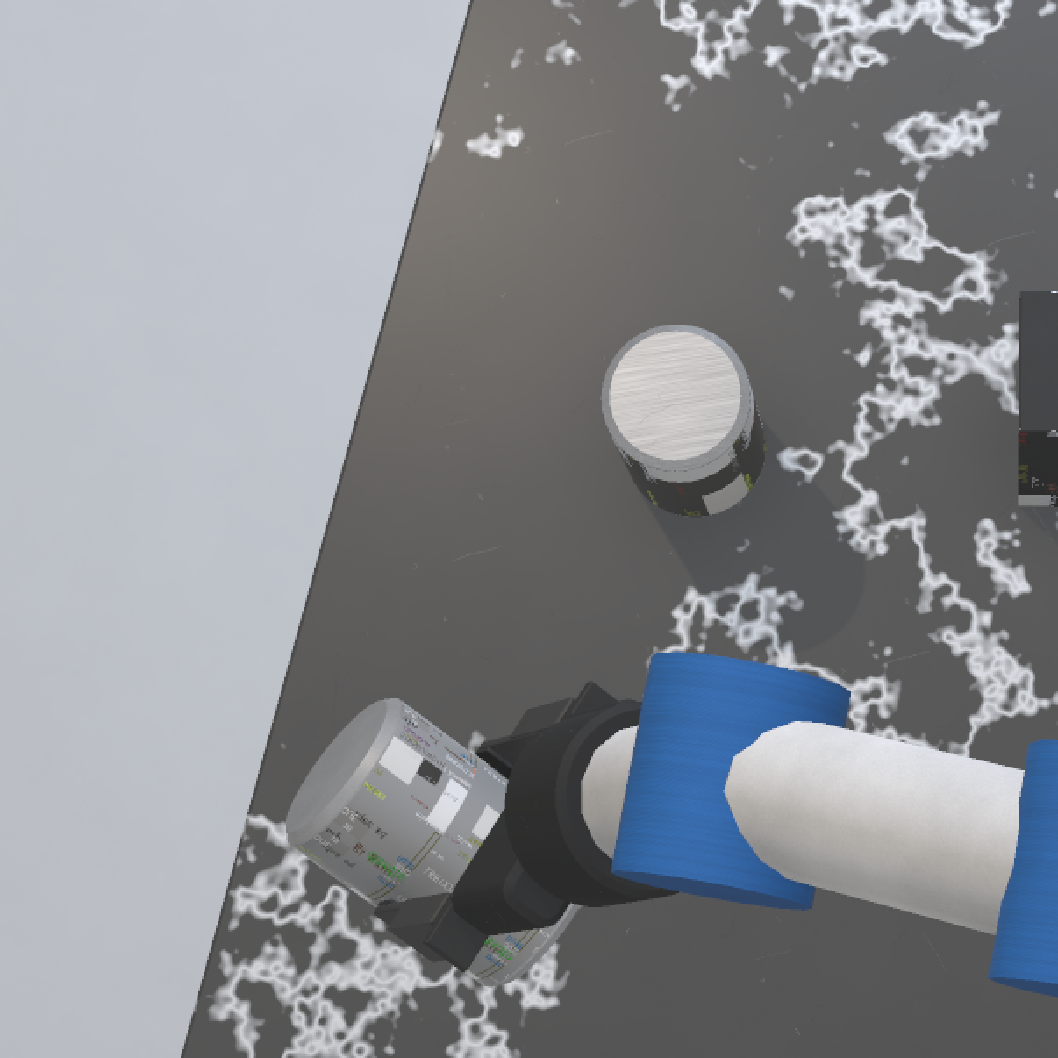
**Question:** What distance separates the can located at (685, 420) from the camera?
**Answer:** It's roughly 1.81m from the lens.

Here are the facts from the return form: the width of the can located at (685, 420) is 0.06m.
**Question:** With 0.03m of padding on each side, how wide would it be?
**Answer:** It works out to 0.12m.

